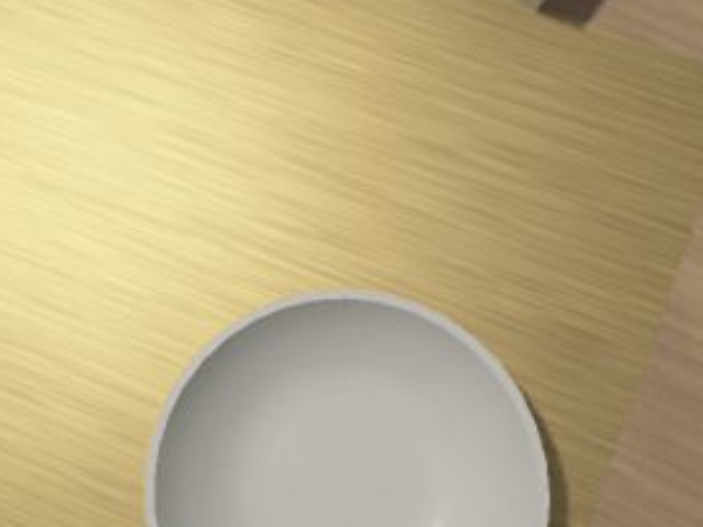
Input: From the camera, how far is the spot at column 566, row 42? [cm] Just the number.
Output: 28
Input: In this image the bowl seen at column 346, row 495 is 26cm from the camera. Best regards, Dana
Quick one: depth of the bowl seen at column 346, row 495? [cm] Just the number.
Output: 26
